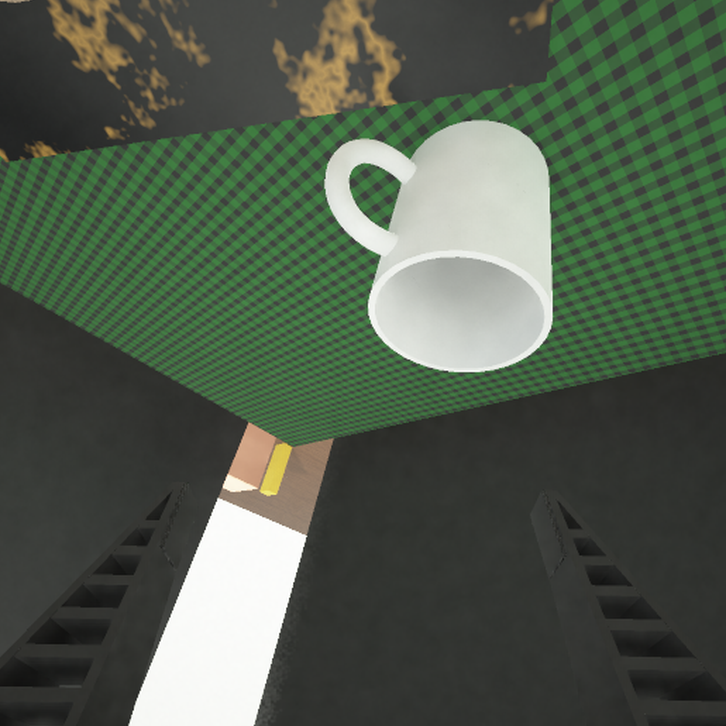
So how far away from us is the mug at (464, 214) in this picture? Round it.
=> Relative to the camera, the mug at (464, 214) sits at a depth of 7 in.
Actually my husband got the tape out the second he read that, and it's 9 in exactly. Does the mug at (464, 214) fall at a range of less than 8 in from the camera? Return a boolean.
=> false
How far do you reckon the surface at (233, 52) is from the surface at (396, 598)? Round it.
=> Taking depth into account, the surface at (233, 52) and the surface at (396, 598) are 25 in apart.
